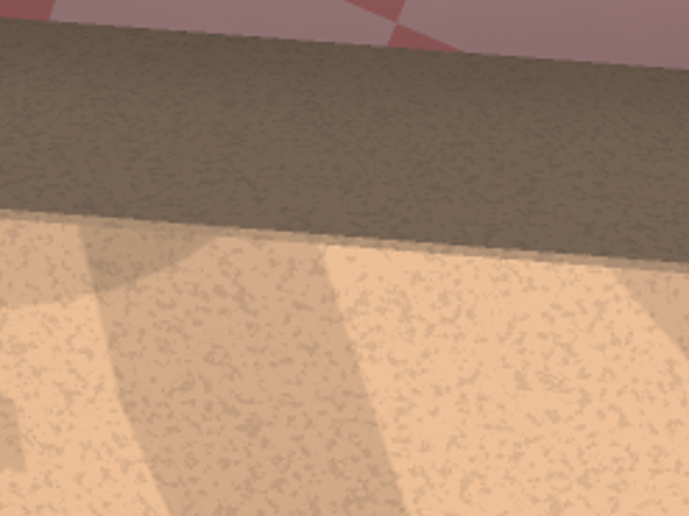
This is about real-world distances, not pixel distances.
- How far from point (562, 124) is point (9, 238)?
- 0.072 meters
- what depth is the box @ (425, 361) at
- 0.161 meters
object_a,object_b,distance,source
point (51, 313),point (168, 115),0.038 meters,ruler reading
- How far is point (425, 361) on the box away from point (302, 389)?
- 0.015 meters
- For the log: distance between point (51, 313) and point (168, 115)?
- 0.038 meters
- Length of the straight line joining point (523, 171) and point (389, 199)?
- 0.02 meters
